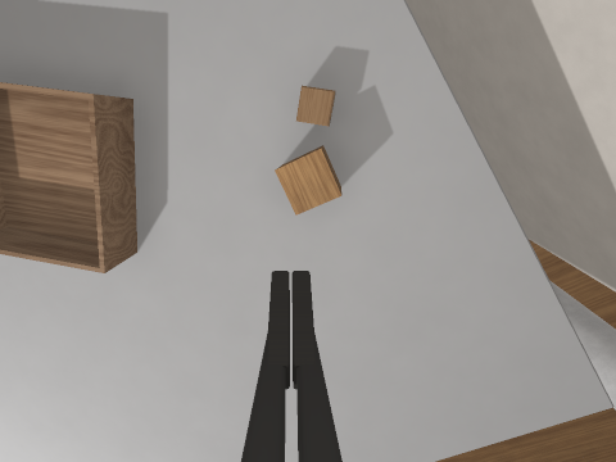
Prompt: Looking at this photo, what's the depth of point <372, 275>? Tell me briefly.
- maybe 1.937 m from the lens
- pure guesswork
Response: The depth is 0.373 m.

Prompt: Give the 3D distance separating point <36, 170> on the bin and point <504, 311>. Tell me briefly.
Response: My estimate is 0.549 m.

